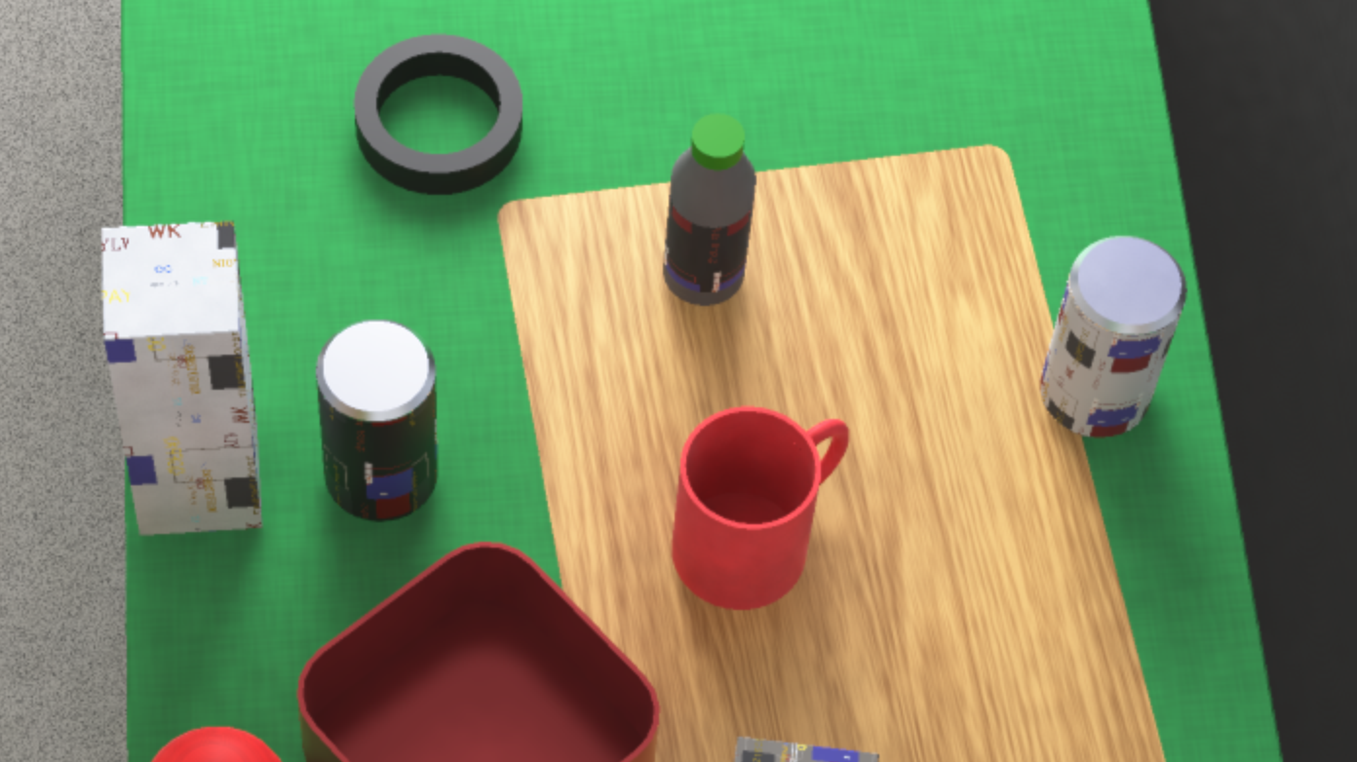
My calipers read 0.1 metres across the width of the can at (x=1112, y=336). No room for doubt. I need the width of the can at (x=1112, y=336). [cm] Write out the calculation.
Actual span = 10.0 cm (as stated)
There's nothing to calculate: the width is 10.0 cm.
